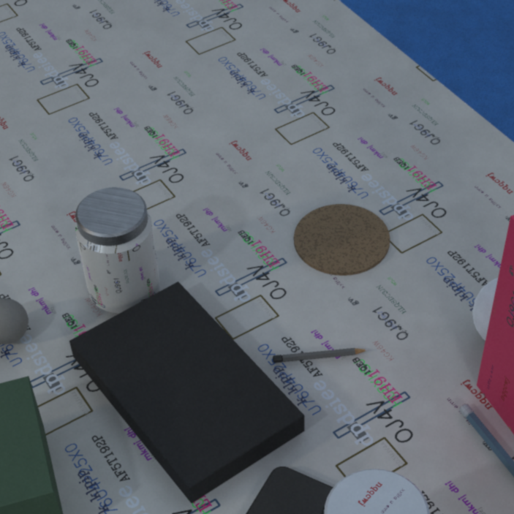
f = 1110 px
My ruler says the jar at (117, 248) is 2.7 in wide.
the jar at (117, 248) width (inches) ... 2.7
